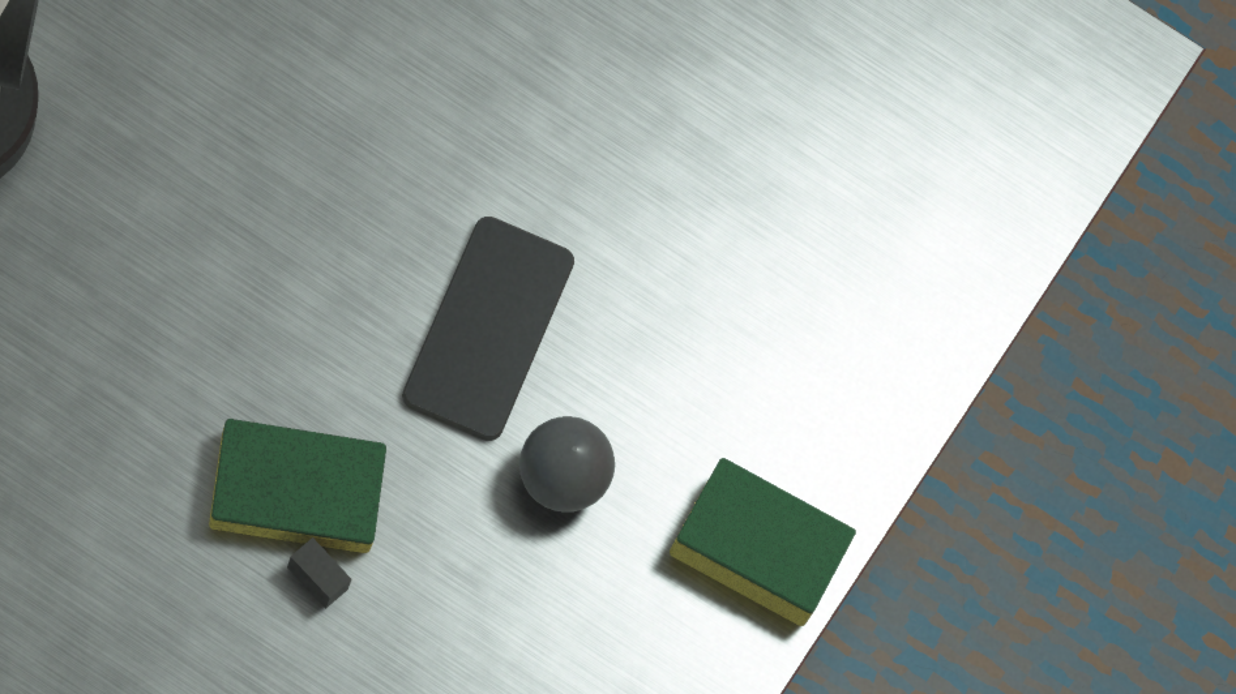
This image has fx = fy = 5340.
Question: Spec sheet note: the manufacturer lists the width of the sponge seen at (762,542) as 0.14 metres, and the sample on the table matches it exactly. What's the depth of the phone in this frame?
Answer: About 4.89 metres

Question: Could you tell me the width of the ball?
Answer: About 0.08 metres

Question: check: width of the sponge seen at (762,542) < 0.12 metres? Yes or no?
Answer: No

